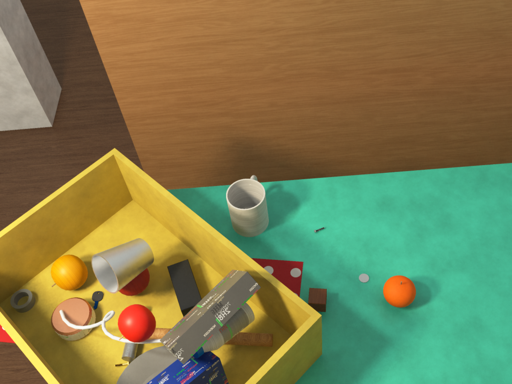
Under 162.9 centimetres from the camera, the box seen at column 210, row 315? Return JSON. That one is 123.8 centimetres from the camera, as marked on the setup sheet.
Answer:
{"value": true}
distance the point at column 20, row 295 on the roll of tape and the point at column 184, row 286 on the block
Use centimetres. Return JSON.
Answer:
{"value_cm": 44.7}
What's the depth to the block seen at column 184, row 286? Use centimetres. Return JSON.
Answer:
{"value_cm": 151.5}
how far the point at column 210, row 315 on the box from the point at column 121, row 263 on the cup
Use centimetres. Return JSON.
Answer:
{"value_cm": 28.4}
